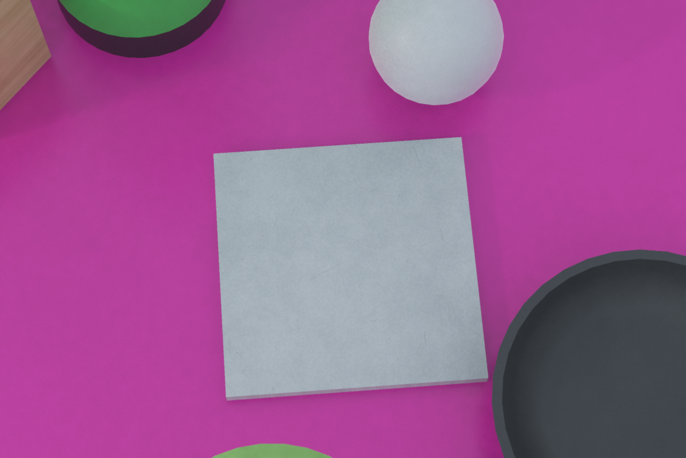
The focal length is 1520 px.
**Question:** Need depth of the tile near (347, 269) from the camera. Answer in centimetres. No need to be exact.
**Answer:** 47 centimetres.

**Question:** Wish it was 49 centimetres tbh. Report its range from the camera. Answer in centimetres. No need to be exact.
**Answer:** 47 centimetres.

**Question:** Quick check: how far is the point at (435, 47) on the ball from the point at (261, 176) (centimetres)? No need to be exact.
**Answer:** 7 centimetres.

